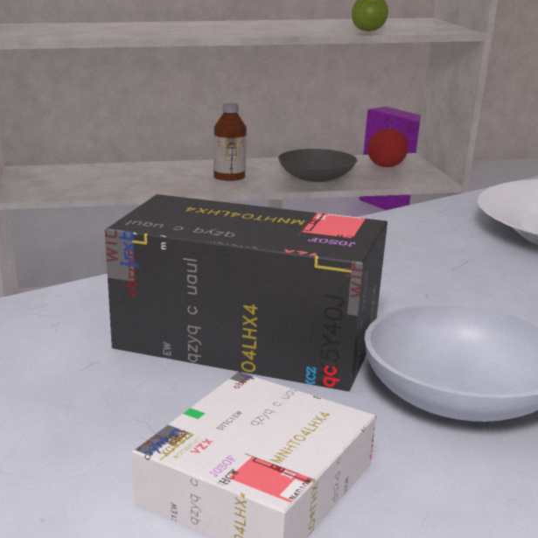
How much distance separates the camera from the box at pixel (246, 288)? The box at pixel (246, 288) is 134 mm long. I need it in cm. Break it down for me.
Actual span = 13.4 cm (given)
Edge pixels: (107, 276), (377, 307)
Apparent span = sqrt((377 - 107)^2 + (307 - 276)^2) = 272 px
Focal length ≈ 830 px
Distance = focal length * actual span / apparent span = 830 * 13.4 / 272 = 40.9 cm
